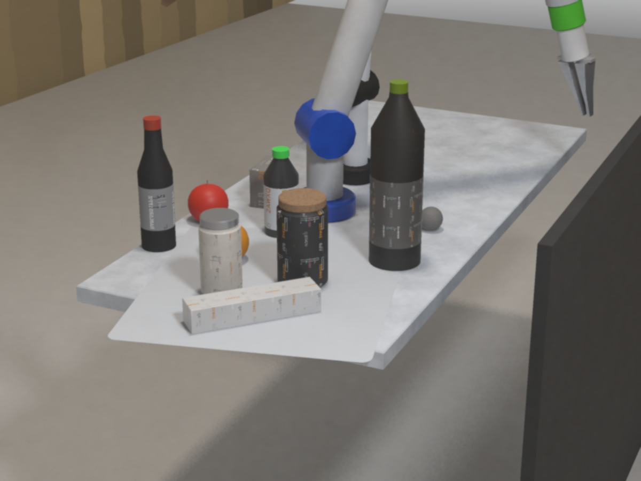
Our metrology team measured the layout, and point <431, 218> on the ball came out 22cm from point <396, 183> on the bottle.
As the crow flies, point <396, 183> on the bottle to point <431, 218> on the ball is 22cm.
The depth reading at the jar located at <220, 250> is 193cm.
